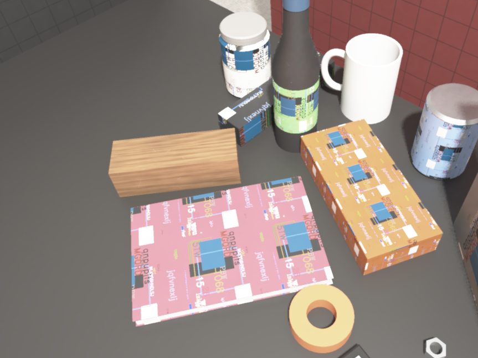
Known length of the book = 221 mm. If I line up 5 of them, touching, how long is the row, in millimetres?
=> That comes to 1105 mm.
